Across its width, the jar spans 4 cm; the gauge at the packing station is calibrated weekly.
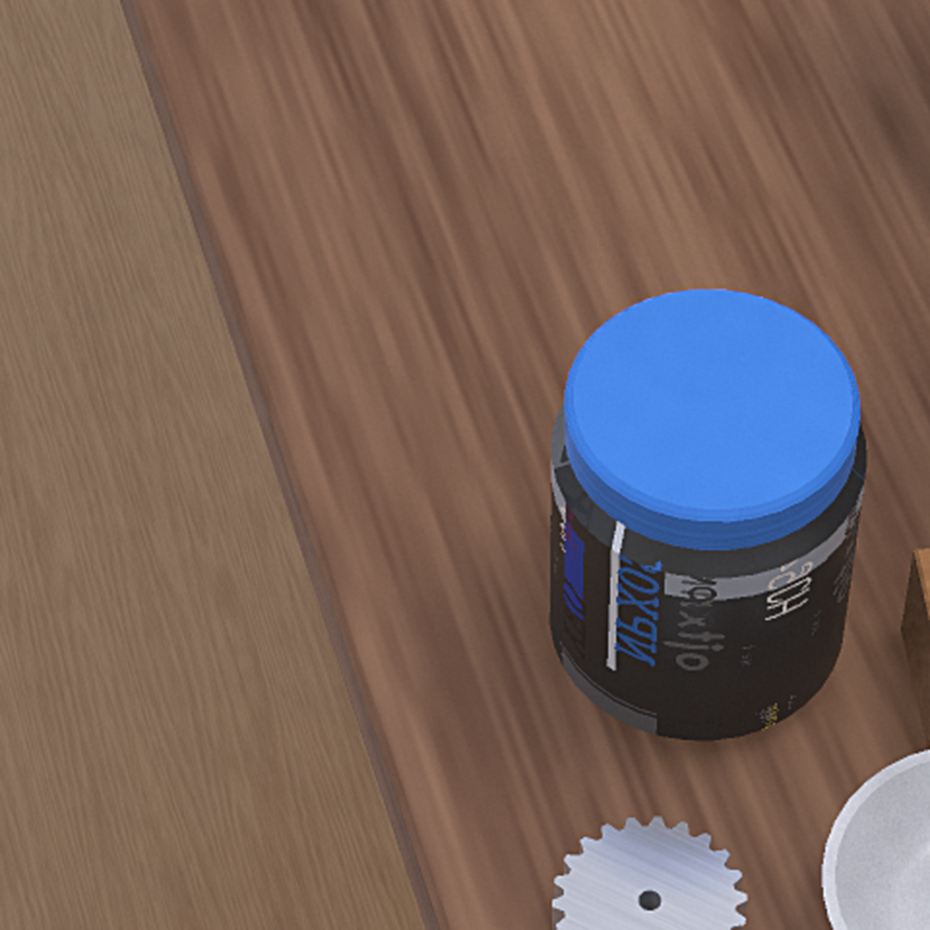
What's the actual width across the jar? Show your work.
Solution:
Physical size ≈ 4.0 cm (your figure)
Answer: 4.0 cm
